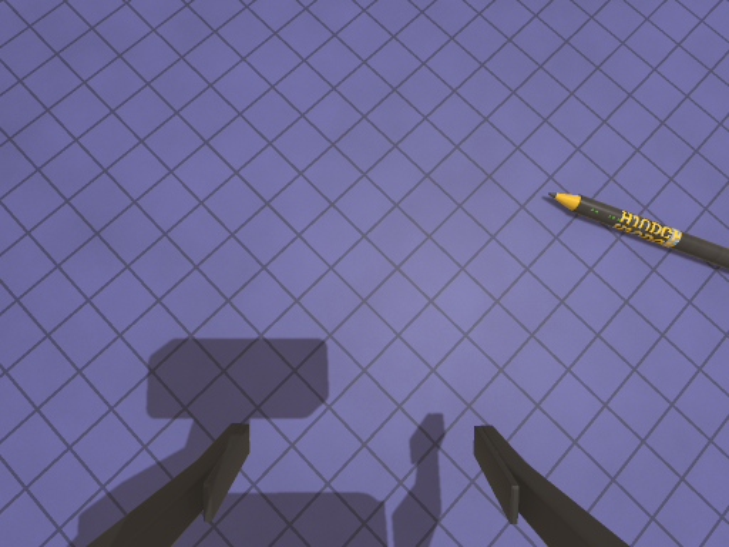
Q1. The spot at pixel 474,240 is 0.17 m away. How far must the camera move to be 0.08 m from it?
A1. That comes to 0.09 m.

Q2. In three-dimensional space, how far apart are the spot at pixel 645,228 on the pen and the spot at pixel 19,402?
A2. I get 0.293 m.

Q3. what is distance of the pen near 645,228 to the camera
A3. It's 0.165 m away.

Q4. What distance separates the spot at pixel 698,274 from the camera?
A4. It's 0.171 m away.

